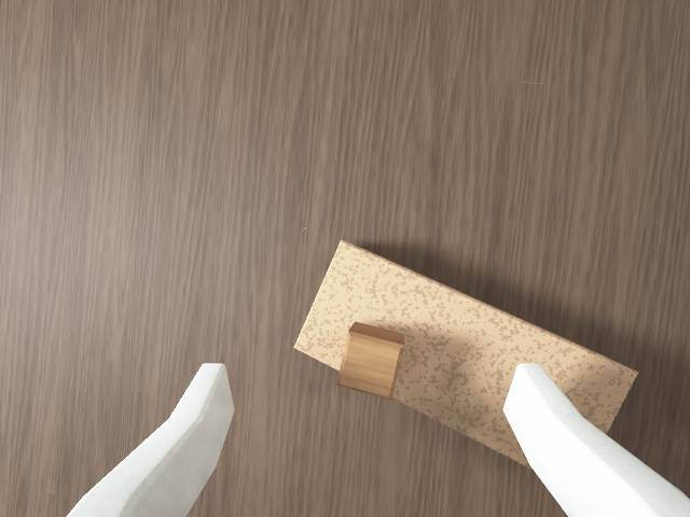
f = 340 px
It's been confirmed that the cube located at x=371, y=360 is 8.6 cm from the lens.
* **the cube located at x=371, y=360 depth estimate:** 8.6 cm.
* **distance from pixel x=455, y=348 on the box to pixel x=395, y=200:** 5.2 cm.
